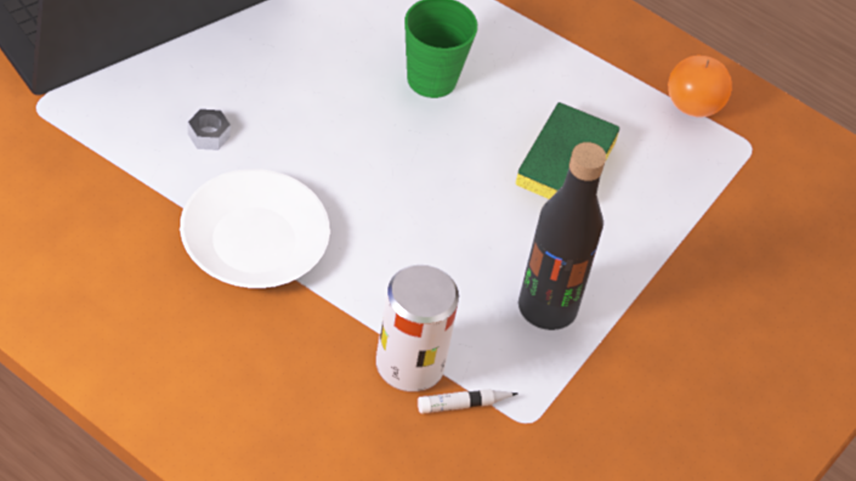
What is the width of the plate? Around 0.5 feet across.
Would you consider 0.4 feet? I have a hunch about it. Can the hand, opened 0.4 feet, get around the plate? no
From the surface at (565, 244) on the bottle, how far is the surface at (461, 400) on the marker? About 0.6 feet.
